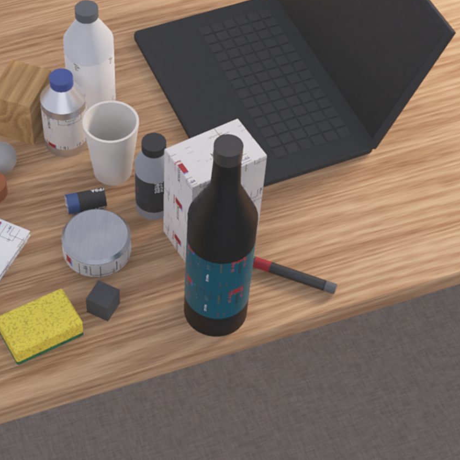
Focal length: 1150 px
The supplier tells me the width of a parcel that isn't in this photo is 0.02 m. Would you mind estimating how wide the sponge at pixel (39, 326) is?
~0.06 m.
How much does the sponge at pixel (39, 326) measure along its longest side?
~0.09 m.
